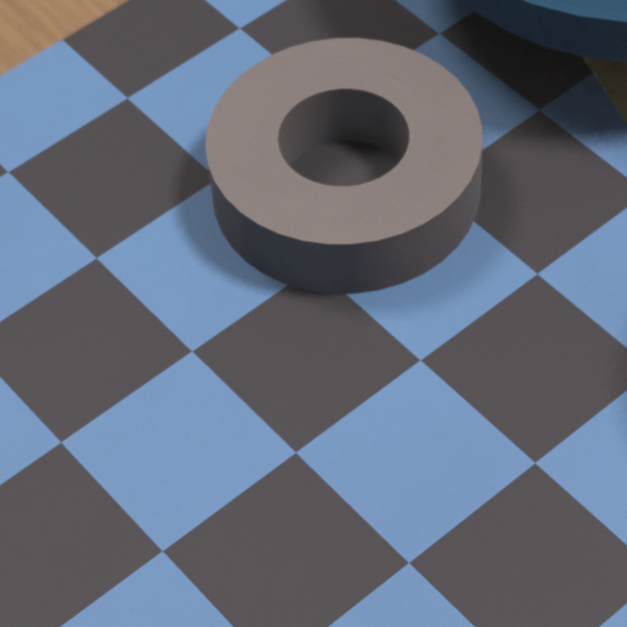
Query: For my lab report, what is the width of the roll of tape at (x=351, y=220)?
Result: 66 millimeters
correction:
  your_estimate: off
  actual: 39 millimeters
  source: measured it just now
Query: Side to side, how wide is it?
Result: 39 millimeters
